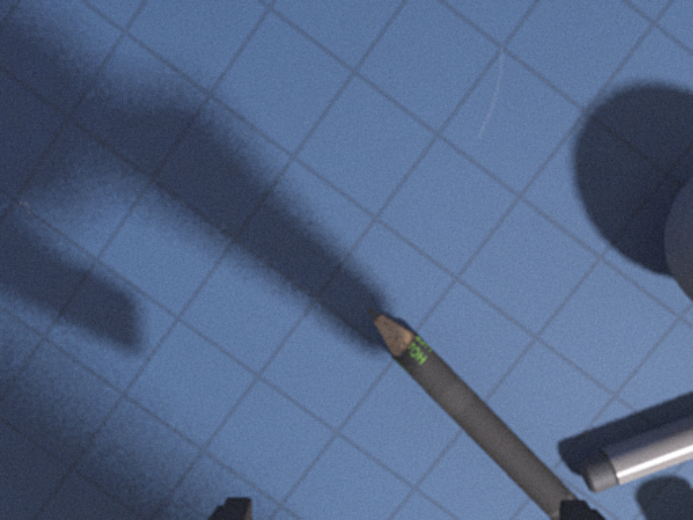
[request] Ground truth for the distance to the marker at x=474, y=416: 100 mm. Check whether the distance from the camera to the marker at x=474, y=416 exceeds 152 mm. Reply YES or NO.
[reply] NO
